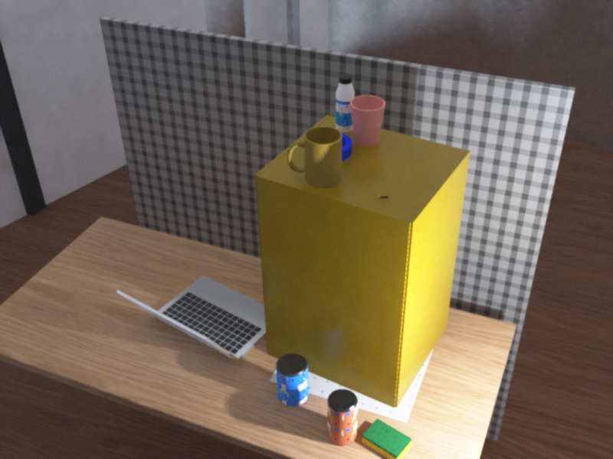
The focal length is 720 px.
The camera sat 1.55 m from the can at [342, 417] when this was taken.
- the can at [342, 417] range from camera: 1.55 m
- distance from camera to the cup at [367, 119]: 1.57 m
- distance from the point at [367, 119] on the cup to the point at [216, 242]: 1.05 m
